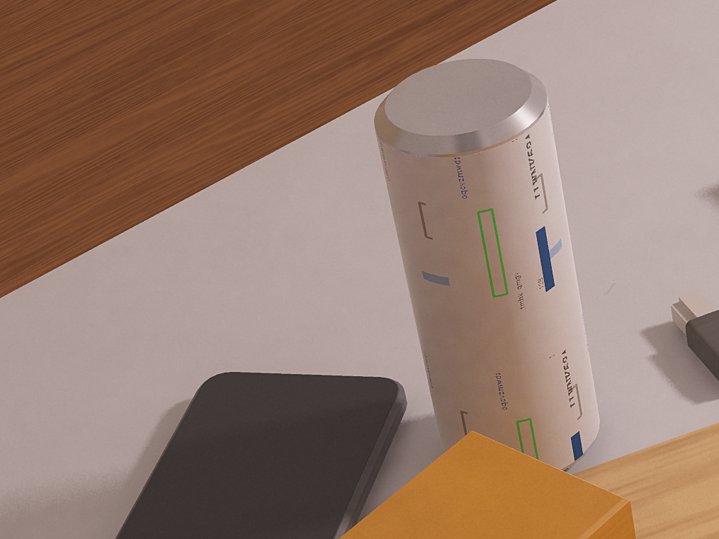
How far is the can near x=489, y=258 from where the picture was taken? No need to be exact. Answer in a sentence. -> Seen from the camera, the can near x=489, y=258 lies at a depth of 70cm.
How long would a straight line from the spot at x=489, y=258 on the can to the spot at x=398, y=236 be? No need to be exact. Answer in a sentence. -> A string stretched from the spot at x=489, y=258 on the can to the spot at x=398, y=236 would measure 3cm.
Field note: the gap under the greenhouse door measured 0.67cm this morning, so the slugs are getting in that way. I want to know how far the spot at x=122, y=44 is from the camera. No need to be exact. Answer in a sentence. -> Seen from the camera, the spot at x=122, y=44 lies at a depth of 289cm.
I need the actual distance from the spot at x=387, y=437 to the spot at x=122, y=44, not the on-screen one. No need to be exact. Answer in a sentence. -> The segment joining the spot at x=387, y=437 and the spot at x=122, y=44 has a length of 216cm.
